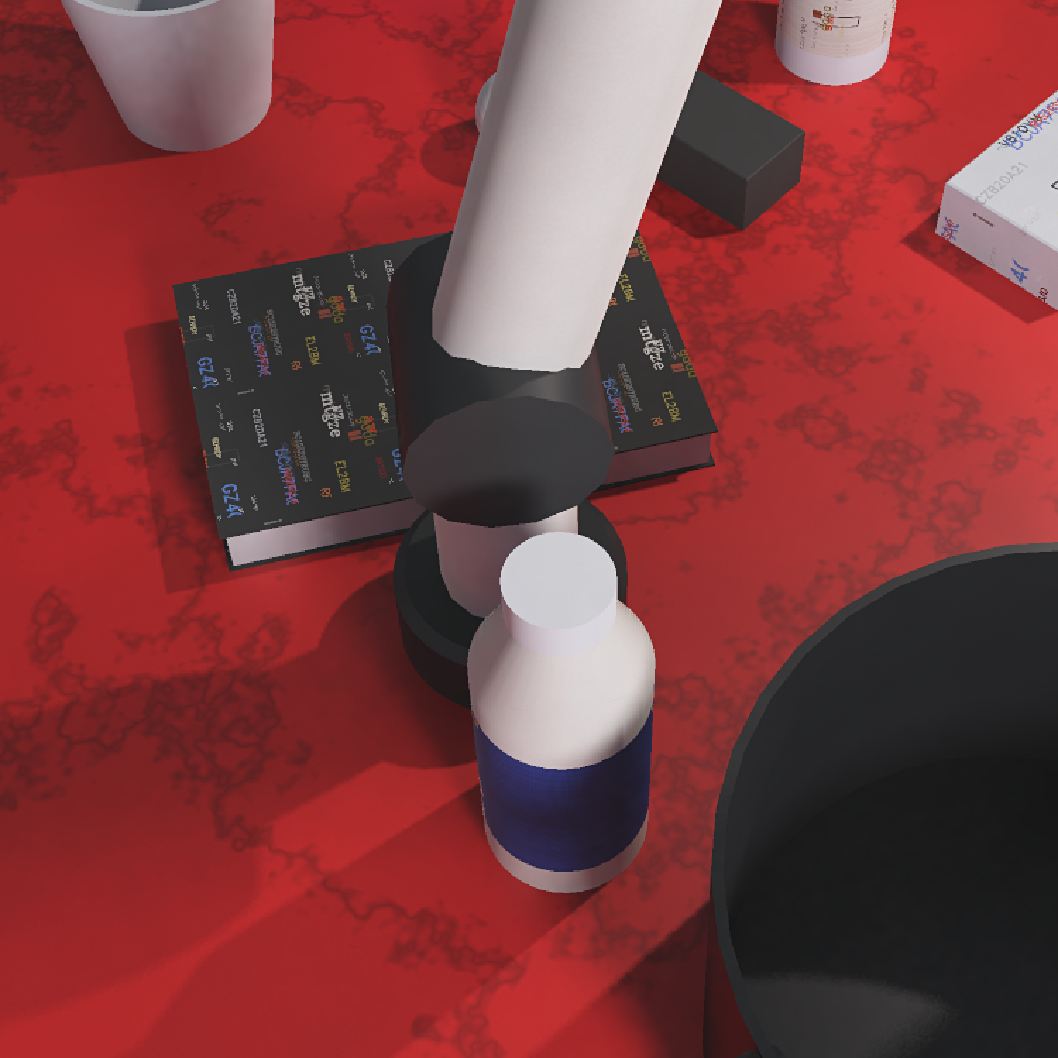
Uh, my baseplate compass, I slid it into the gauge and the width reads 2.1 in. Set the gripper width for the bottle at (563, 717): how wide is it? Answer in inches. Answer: 1.9 in.
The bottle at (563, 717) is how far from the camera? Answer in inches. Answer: 19.3 in.
